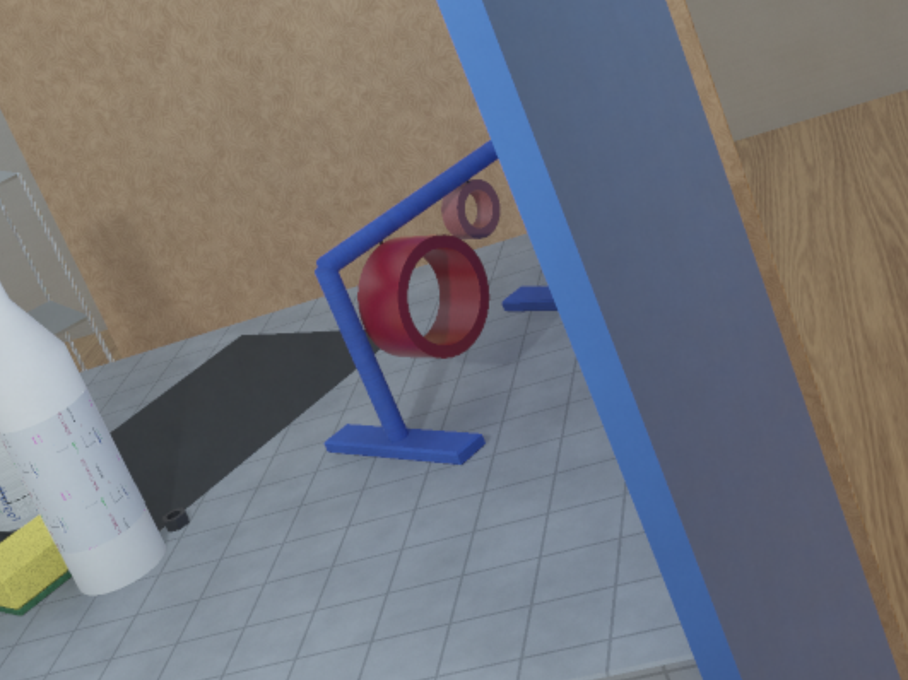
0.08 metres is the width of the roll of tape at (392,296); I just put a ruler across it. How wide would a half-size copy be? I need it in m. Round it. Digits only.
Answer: 0.04
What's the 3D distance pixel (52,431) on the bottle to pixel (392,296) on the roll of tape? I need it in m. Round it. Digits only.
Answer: 0.21
